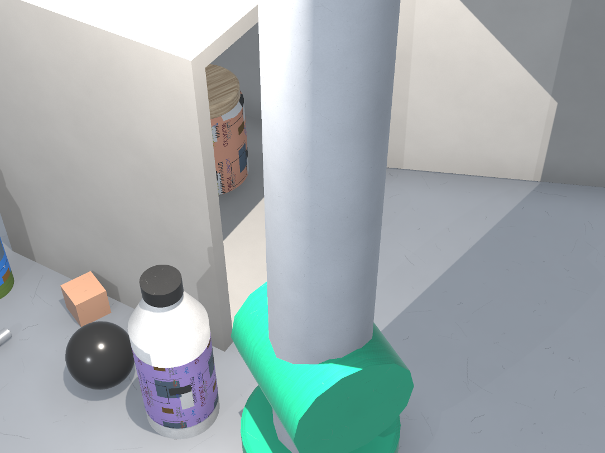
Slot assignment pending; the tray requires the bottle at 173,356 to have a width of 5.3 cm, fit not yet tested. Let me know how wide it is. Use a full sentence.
The width across the bottle at 173,356 works out to 5.8 cm.
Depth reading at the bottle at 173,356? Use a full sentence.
The depth of the bottle at 173,356 is 71 cm.
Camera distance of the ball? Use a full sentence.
The ball sits 78.1 cm from the camera.
